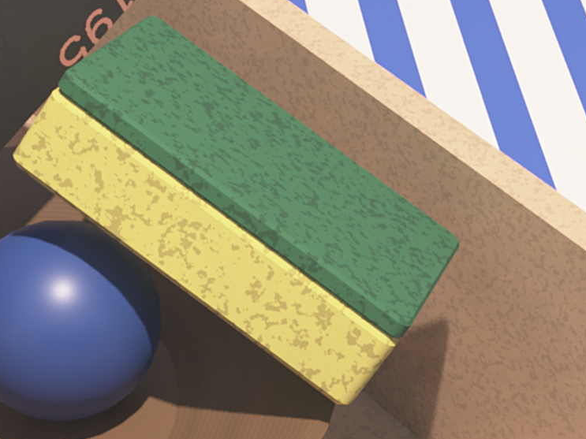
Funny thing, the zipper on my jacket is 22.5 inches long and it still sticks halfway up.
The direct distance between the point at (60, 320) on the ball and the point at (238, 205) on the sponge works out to 2.4 inches.
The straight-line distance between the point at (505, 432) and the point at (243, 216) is 5.6 inches.
